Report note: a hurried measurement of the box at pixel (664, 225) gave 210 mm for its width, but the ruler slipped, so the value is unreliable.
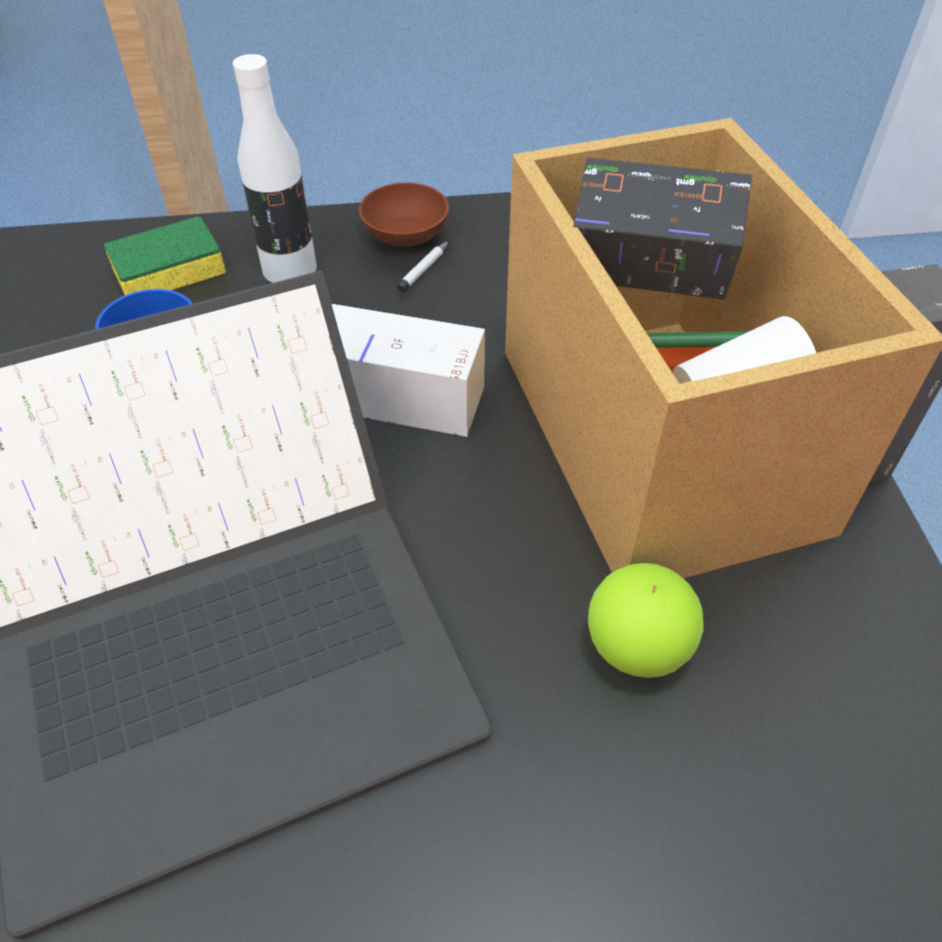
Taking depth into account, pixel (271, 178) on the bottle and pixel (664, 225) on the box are 416 mm apart.
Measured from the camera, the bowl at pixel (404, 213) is 1045 mm away.
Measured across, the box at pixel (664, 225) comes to 124 mm.
